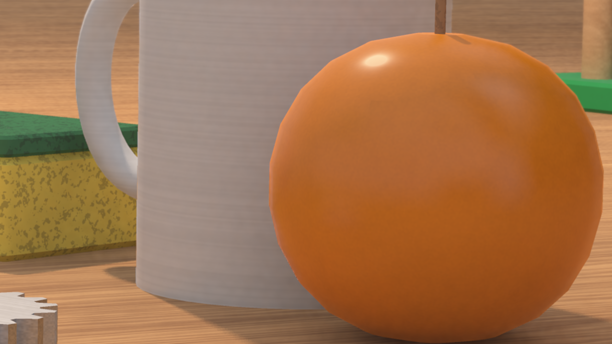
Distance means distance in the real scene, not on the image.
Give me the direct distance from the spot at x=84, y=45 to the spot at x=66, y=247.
57 mm
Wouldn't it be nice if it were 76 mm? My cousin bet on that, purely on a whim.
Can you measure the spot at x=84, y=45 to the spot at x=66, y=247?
57 mm
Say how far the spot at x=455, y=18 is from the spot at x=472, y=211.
1777 mm
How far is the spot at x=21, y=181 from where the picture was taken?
701 mm
